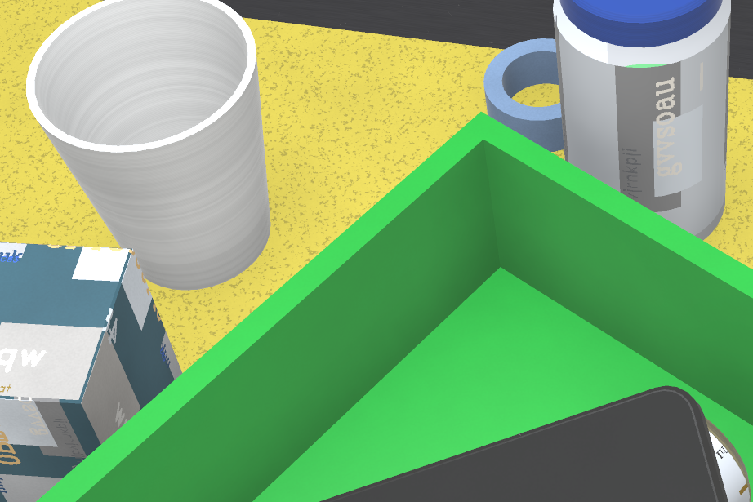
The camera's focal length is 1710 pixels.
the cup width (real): 0.076 m
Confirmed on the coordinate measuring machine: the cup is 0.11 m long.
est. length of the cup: 0.11 m
